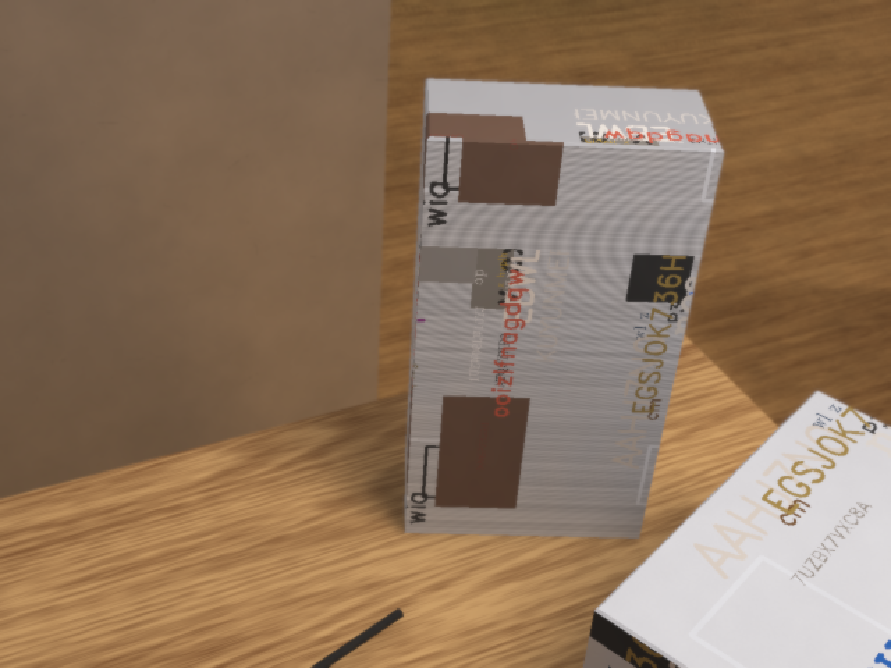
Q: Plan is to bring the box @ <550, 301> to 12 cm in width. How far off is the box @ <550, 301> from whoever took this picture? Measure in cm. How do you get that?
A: Physical size ≈ 8.8 cm
Edges: (414, 304), (687, 318)
Apparent size = √((687 − 414)² + (318 − 304)²) = 273 px
Focal length ≈ 1240 px
Distance from the camera = focal length × physical size ÷ apparent size = 1240 × 8.8 ÷ 273 = 40.0 cm
